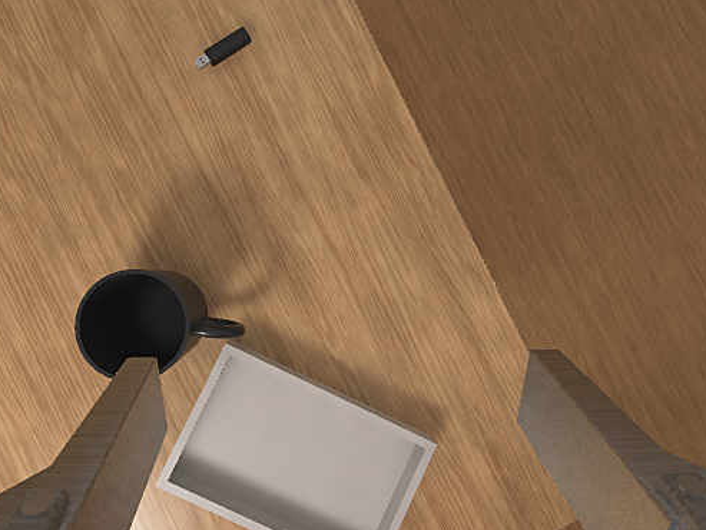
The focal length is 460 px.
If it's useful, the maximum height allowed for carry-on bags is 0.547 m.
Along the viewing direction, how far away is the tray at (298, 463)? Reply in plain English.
Measured from the camera, the tray at (298, 463) is 0.4 m away.

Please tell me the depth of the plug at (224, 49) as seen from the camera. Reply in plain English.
The camera is separated from the plug at (224, 49) by 0.388 m.

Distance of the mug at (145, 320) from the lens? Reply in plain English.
The mug at (145, 320) sits 0.38 m from the camera.

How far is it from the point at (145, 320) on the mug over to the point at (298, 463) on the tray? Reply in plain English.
The straight-line distance between the point at (145, 320) on the mug and the point at (298, 463) on the tray is 0.182 m.

